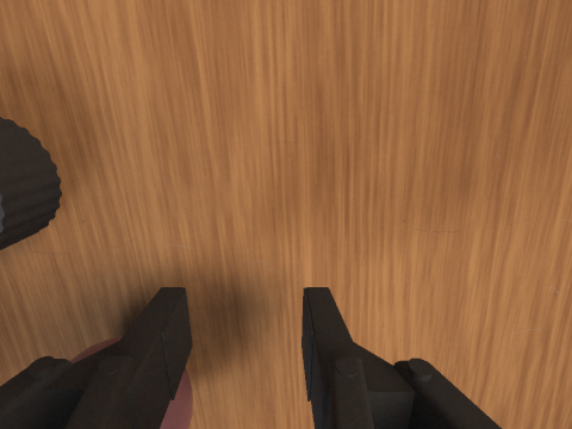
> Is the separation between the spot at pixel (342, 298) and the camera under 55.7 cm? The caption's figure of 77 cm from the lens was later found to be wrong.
Yes
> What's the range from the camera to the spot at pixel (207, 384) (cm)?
14.8 cm
